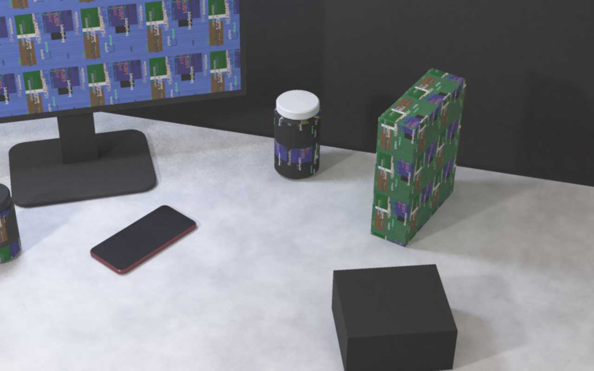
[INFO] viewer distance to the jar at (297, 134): 1.68 m
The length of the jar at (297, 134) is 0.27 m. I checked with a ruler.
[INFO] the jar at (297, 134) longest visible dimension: 0.27 m
